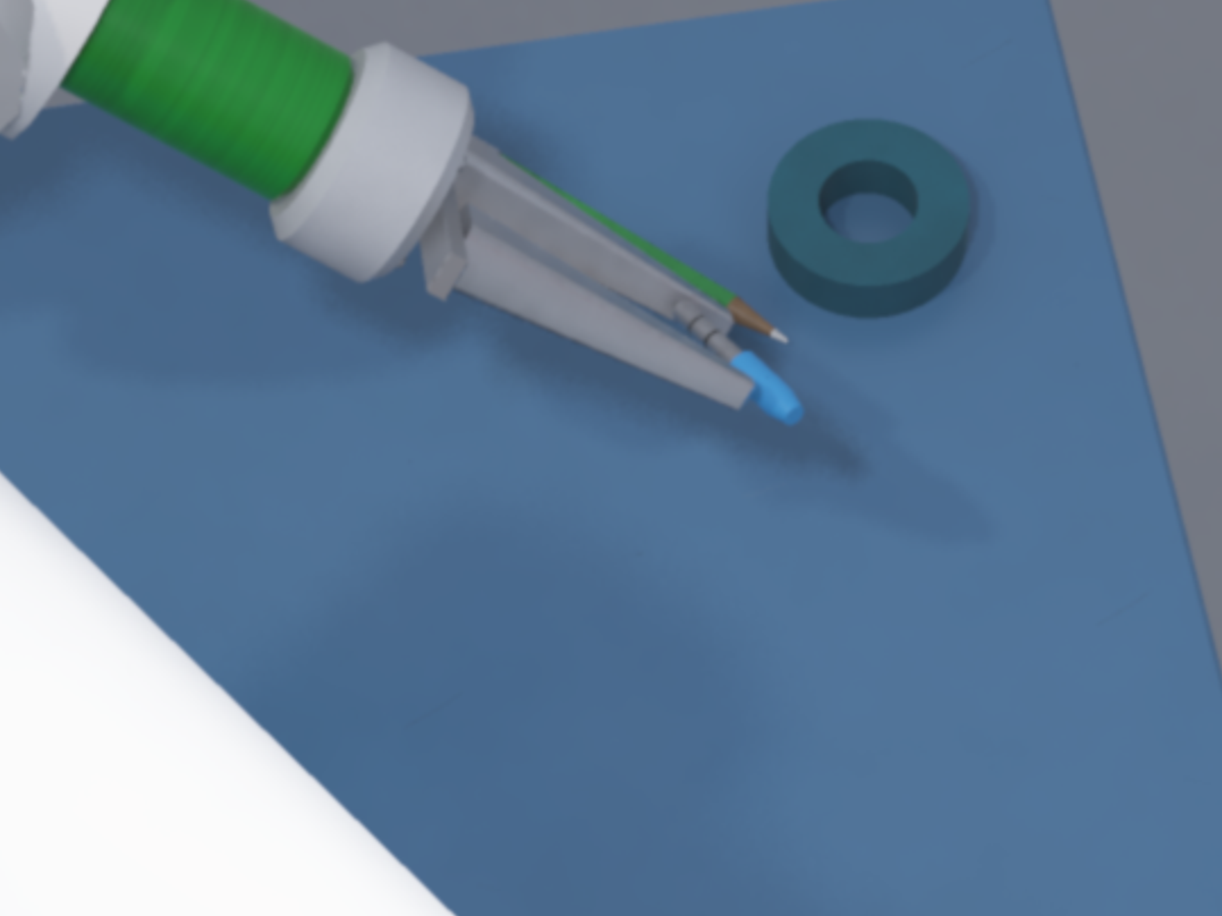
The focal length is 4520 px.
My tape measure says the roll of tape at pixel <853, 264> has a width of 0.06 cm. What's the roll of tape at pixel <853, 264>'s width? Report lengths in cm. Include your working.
0.06 cm can't be right, so I'll go by the picture.
Depth ≈ 143.7 cm
Edge pixels: (767, 217), (966, 217)
Apparent size = 966 - 767 = 199 px
Physical size = depth × apparent size / focal length = 143.7 × 199 / 4520 = 6.3 cm
